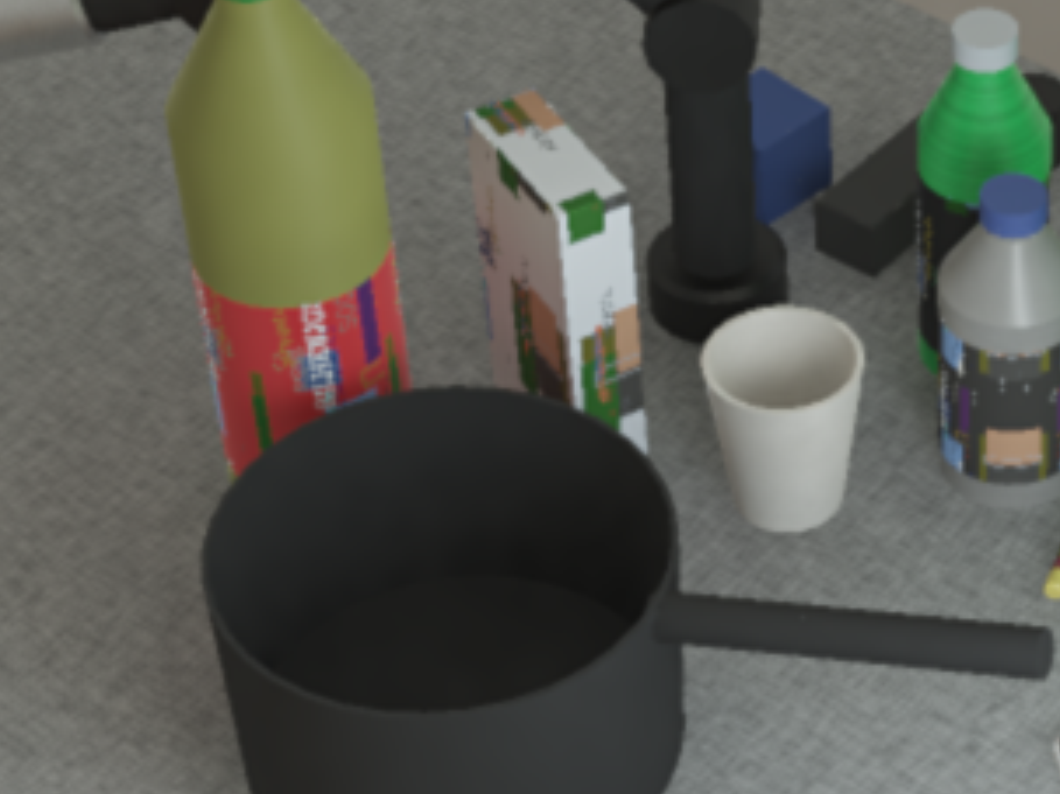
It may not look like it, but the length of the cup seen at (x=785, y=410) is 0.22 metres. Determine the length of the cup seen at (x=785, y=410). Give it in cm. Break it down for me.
Physical size = 22.0 cm (from the question)
Answer: 22.0 cm
